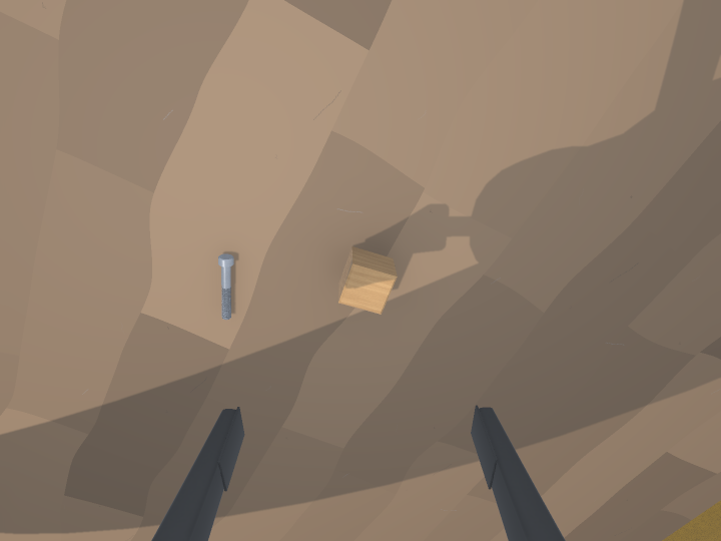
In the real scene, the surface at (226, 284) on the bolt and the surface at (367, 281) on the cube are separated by 7.6 centimetres, point to point.
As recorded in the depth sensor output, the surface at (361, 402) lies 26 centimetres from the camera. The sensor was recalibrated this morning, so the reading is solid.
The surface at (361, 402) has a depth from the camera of 26 centimetres.
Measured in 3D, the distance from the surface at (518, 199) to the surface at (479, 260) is 3.8 centimetres.
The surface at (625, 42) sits 17 centimetres from the camera.
